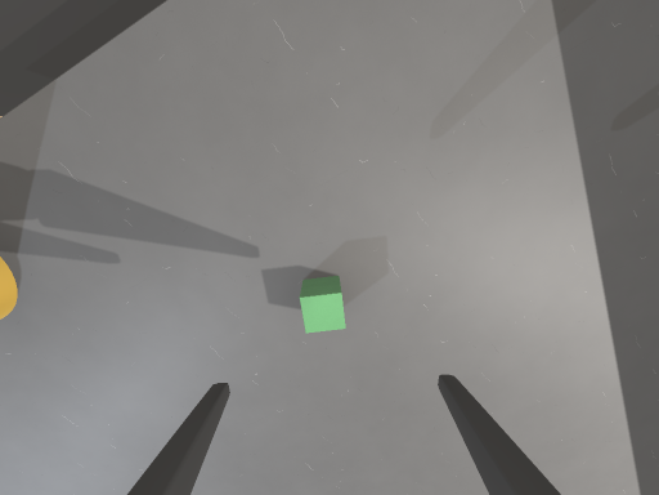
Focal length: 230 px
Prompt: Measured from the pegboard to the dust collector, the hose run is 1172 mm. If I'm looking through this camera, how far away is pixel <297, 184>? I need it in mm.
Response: 179

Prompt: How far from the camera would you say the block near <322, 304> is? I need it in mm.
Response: 174

